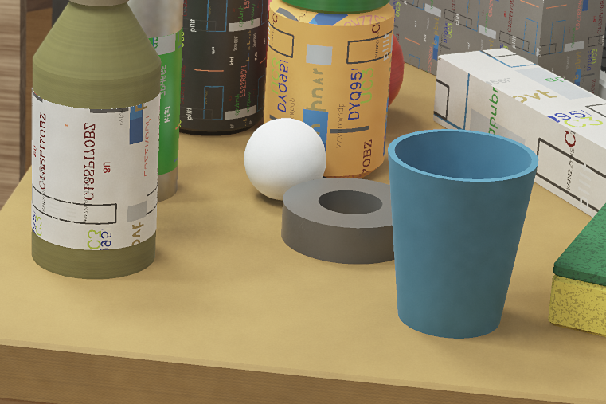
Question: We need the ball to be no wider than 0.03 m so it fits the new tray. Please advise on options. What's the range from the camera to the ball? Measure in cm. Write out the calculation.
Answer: True size: about 4.2 cm
Endpoints: (247, 176), (318, 136)
Apparent size = sqrt((318 - 247)^2 + (176 - 136)^2) = 81 px
Focal length: about 1990 px
Depth = focal length * true size / apparent size = 1990 * 4.2 / 81 = 103.2 cm
